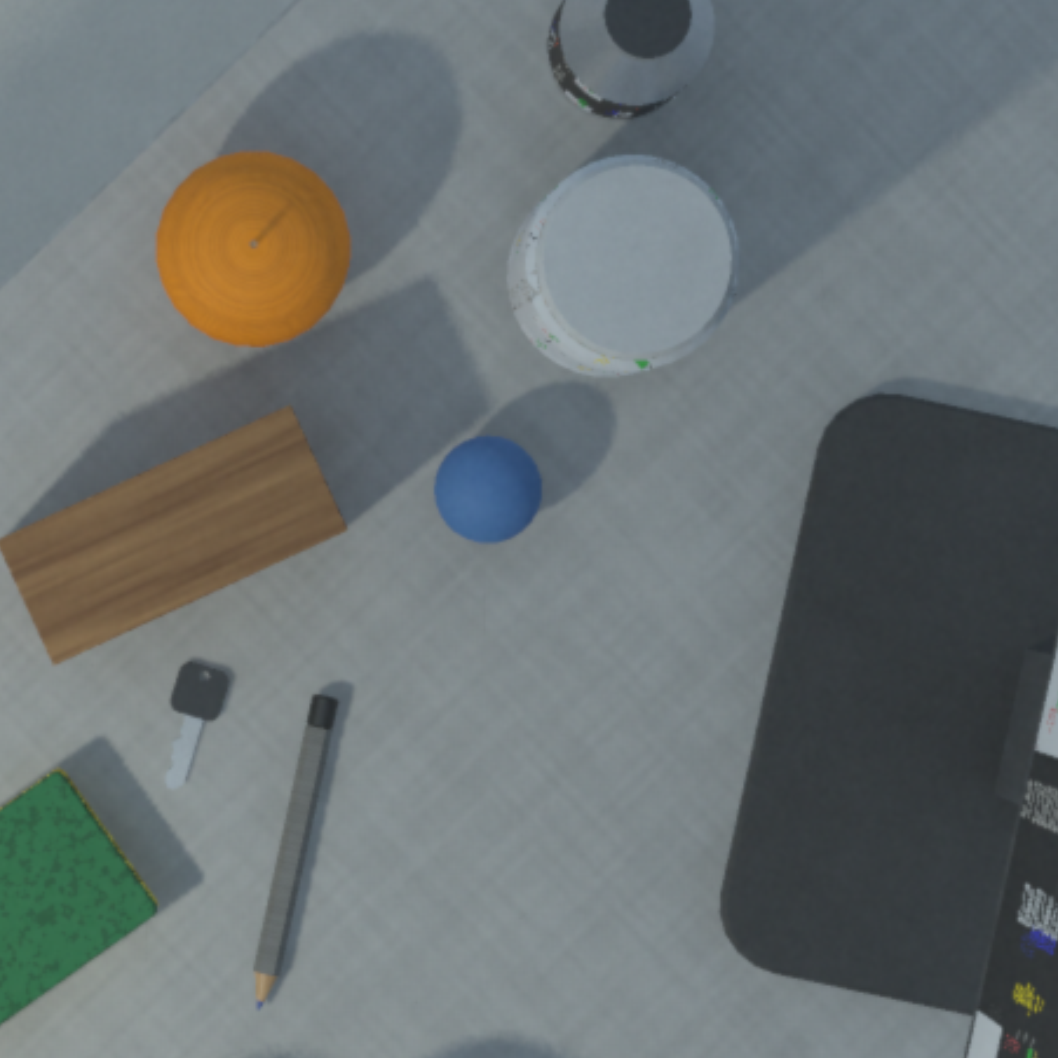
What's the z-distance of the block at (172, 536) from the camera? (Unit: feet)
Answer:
5.9 feet
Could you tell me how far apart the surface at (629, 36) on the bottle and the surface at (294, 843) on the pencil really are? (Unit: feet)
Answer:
1.1 feet
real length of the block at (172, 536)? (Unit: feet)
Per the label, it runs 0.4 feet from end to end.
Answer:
0.4 feet
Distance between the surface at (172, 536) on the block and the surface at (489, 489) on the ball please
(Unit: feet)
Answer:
0.4 feet
